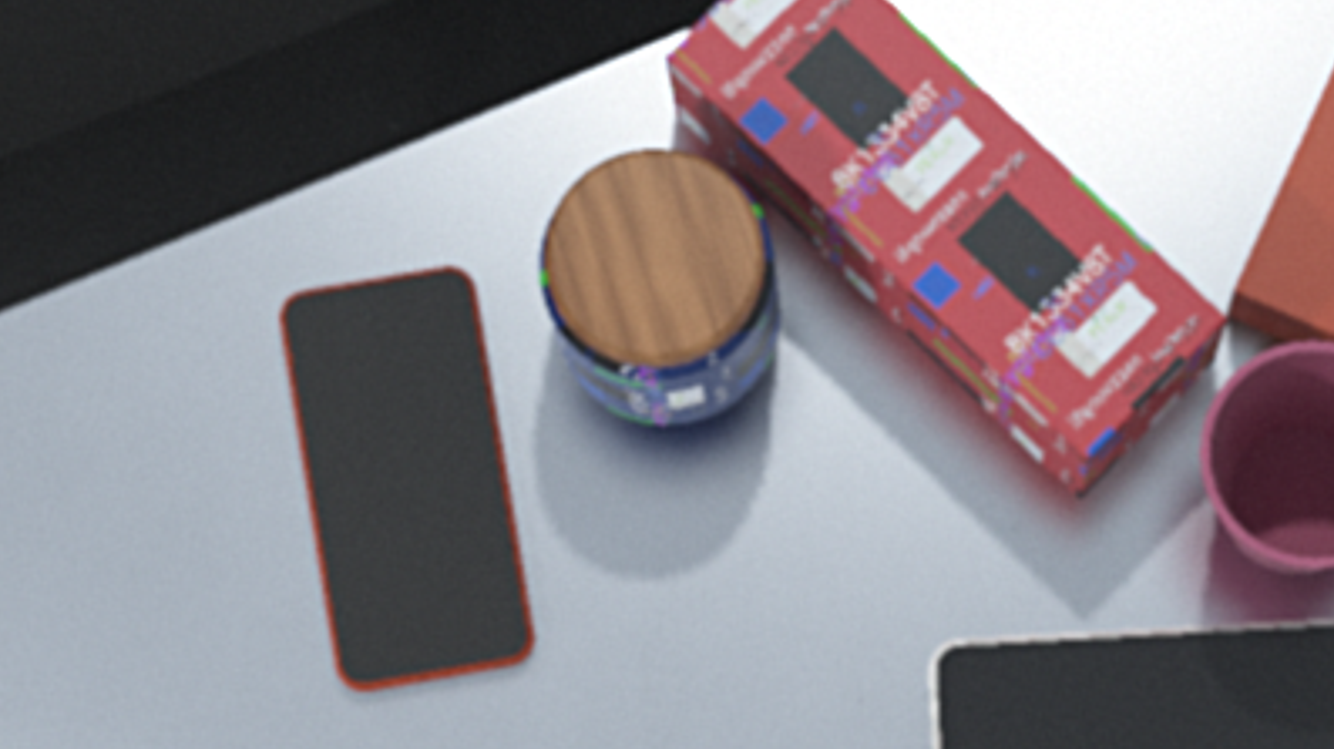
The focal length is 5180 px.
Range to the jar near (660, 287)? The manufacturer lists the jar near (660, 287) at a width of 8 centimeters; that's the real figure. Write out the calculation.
Actual span = 8.0 cm, as given
Opposite edges: (547, 314), (772, 257)
Span in the image = sqrt((772 - 547)^2 + (314 - 257)^2) = 232 px
Distance = focal length * actual span / span in the image = 5180 * 8.0 / 232 = 178.6 cm
